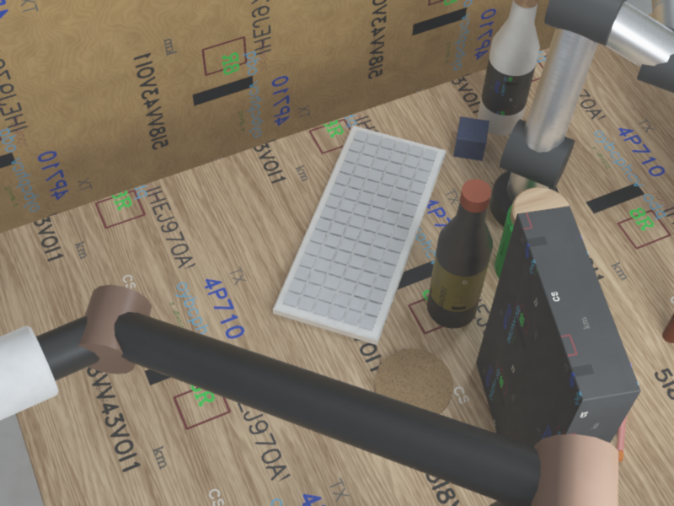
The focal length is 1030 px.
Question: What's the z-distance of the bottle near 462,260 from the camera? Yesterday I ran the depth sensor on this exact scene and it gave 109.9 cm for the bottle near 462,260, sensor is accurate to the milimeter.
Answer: 109.9 cm.

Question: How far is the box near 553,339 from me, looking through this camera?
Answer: 89.5 cm.

